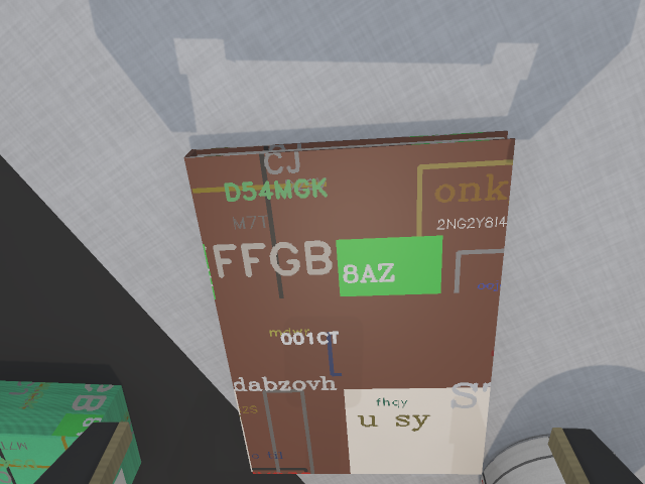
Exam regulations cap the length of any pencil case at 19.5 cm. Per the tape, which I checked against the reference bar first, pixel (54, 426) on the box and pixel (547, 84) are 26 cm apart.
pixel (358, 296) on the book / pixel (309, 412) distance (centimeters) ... 7.3
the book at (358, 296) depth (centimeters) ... 21.3
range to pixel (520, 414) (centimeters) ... 25.4
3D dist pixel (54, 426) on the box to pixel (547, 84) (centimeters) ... 26
